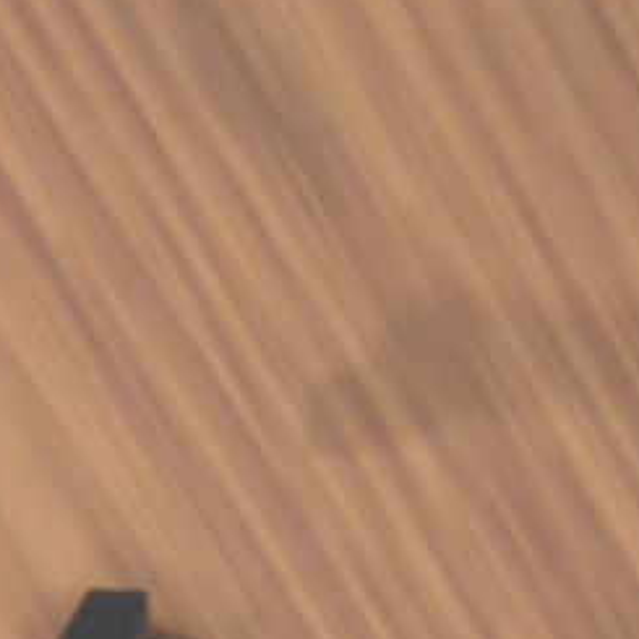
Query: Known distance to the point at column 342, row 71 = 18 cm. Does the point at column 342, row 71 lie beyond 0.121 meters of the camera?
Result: yes
